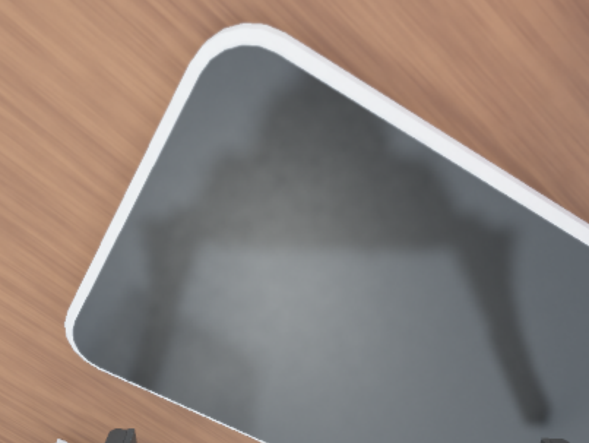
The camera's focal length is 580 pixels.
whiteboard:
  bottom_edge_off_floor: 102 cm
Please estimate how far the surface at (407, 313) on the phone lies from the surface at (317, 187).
3 cm
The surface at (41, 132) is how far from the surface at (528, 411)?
10.8 cm
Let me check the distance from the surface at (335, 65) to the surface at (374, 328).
4.8 cm
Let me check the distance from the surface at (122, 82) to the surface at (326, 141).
3.6 cm
